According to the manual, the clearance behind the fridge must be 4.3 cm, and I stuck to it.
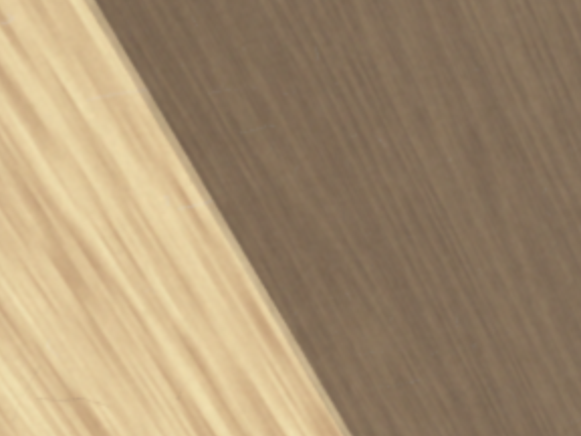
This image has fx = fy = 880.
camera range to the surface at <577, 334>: 116 cm
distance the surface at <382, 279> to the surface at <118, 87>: 91 cm
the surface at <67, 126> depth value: 19 cm
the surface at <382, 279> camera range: 109 cm
